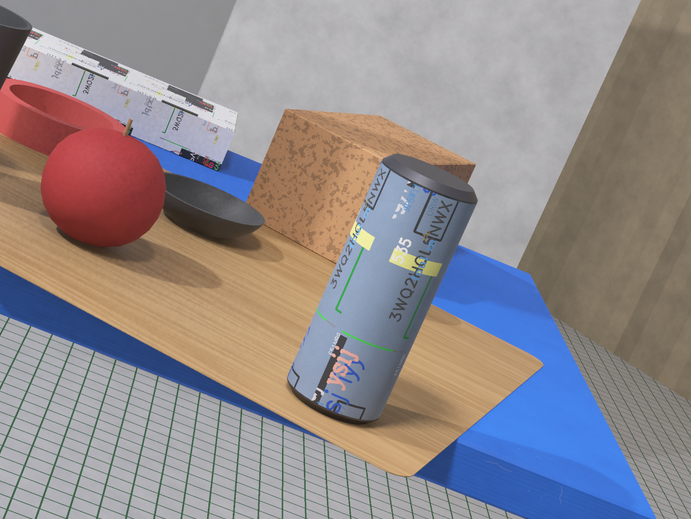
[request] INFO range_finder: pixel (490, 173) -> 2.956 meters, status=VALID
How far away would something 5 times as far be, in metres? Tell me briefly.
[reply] It works out to 14.78 meters.
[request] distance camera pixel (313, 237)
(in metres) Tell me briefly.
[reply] It's 1.173 meters away.
